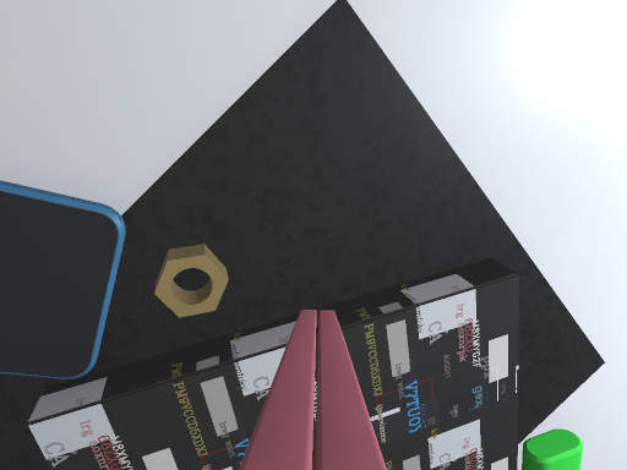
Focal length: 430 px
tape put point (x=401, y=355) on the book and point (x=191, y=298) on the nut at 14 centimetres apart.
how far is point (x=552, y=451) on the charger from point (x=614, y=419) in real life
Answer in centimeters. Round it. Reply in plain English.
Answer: As the crow flies, point (x=552, y=451) on the charger to point (x=614, y=419) is 10 centimetres.
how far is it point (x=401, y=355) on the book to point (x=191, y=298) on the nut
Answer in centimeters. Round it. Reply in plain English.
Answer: Measured in 3D, the distance from point (x=401, y=355) on the book to point (x=191, y=298) on the nut is 14 centimetres.
